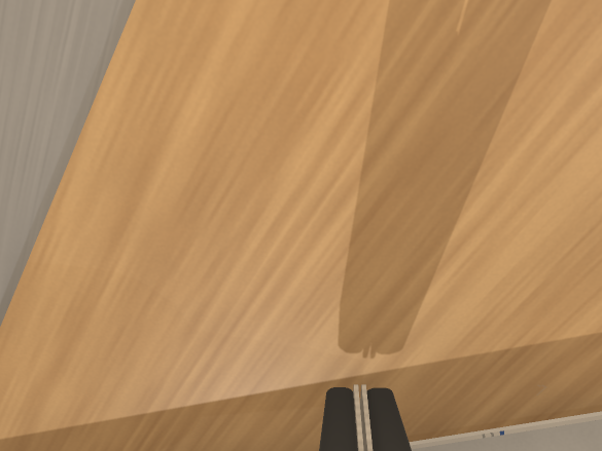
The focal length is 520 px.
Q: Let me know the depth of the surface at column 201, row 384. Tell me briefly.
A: About 4.9 inches.
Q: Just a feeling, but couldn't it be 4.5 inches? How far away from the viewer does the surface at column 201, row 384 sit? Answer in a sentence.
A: It's about 4.9 inches away.
